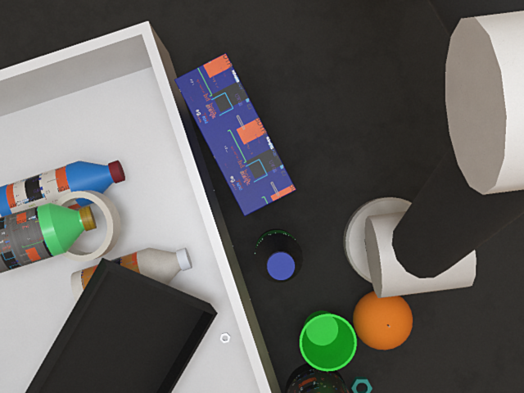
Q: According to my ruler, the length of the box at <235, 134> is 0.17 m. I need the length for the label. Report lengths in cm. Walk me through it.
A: True size ≈ 17.0 cm (given)
So the length is 17.0 cm.
